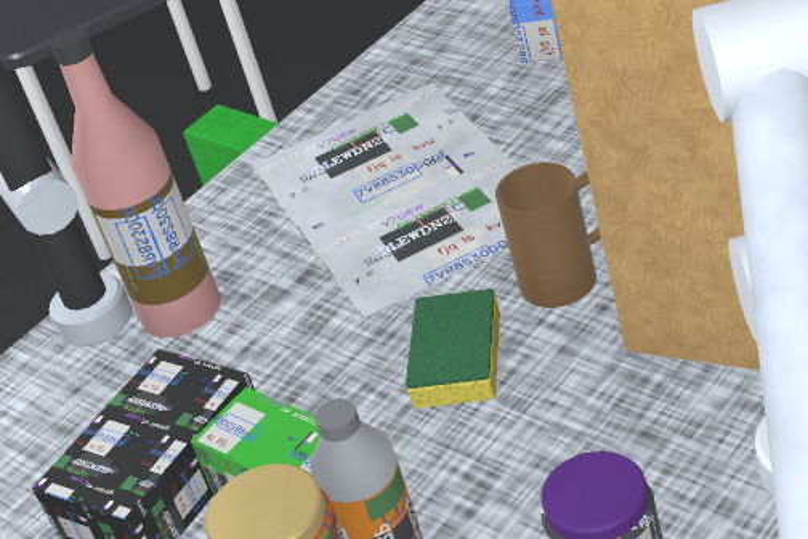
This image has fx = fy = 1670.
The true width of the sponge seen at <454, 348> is 0.07 m.
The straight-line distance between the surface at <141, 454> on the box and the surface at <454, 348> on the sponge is 0.26 m.
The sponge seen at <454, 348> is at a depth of 1.38 m.
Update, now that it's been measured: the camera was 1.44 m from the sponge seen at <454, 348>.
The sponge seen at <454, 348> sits 1.44 m from the camera.
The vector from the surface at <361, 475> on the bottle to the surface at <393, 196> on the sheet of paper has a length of 0.5 m.
